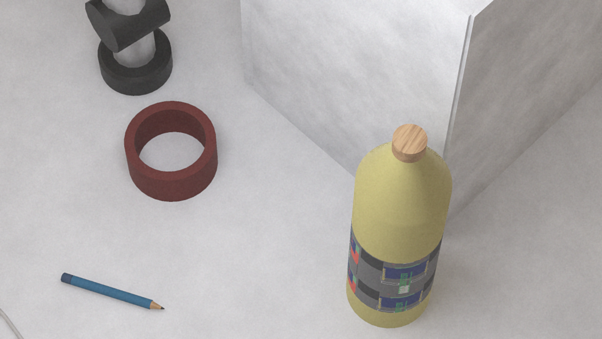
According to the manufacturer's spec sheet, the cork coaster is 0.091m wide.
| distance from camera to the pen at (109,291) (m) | 1.52 |
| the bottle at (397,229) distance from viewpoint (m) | 1.31 |
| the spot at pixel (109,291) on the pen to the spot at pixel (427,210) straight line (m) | 0.39 |
